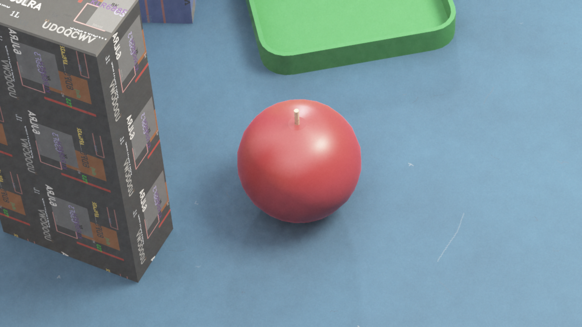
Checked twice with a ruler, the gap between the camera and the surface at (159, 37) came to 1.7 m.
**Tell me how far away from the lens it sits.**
1.7 m.

